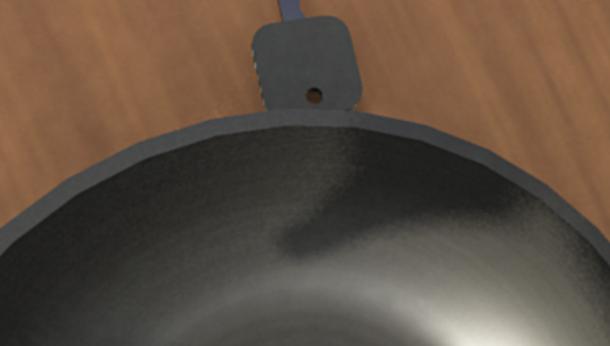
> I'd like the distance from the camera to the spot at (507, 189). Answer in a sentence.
The camera is 12.7cm from the spot at (507, 189).
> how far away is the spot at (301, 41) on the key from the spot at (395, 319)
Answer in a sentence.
I get 6.7cm.
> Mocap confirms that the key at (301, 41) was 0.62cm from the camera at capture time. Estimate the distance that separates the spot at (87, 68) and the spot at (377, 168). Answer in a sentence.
They're about 7.2cm apart.
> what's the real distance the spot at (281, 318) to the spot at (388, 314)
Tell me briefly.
Roughly 2.3cm.
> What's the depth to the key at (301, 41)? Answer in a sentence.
0.62cm can't be right. It looks like about 16.5cm.
